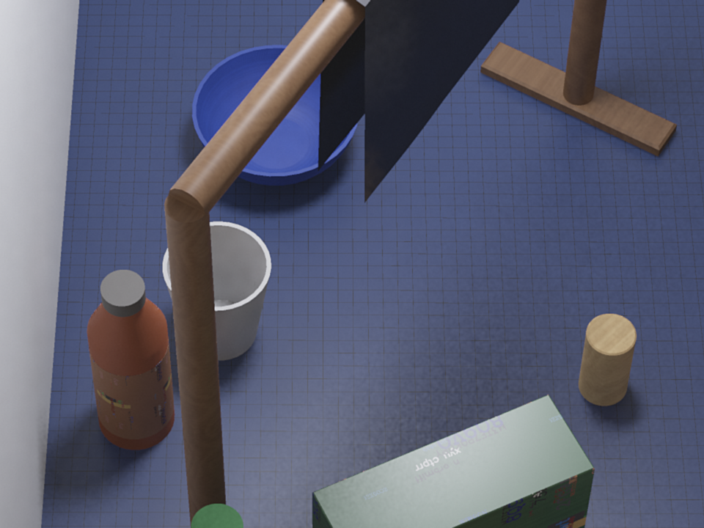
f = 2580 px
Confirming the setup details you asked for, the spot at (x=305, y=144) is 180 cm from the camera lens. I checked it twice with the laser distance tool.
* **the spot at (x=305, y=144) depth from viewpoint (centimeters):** 180
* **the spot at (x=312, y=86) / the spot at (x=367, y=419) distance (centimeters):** 27
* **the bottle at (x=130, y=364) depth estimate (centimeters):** 158
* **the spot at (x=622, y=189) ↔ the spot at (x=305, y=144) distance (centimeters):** 22
